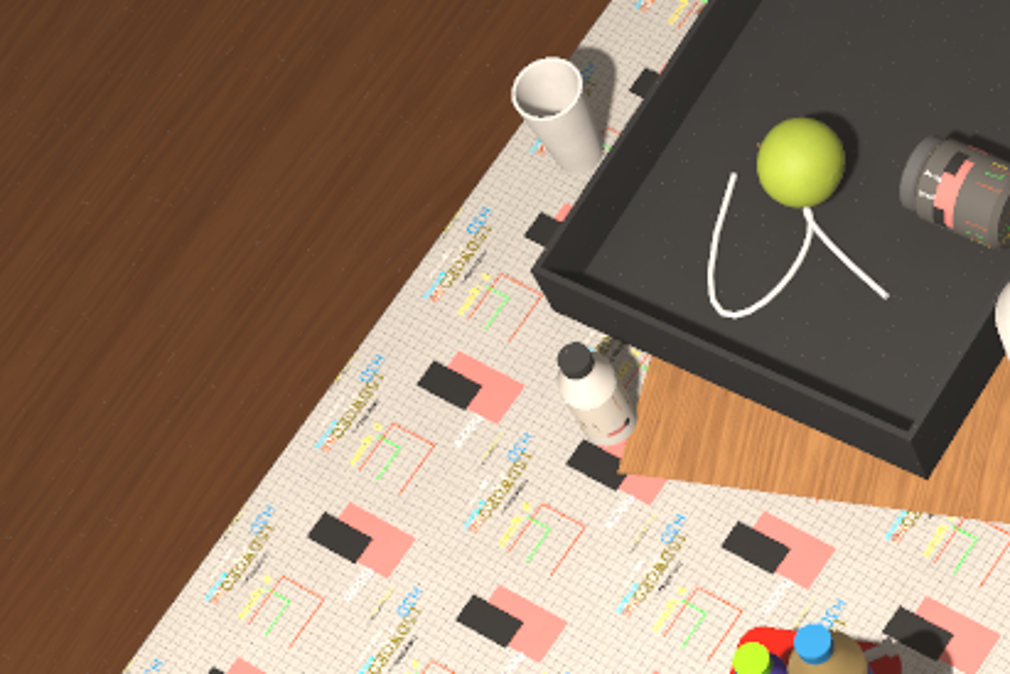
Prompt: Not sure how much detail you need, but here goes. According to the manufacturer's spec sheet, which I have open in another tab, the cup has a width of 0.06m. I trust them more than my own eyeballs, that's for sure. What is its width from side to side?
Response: According to the information above, 0.06m.

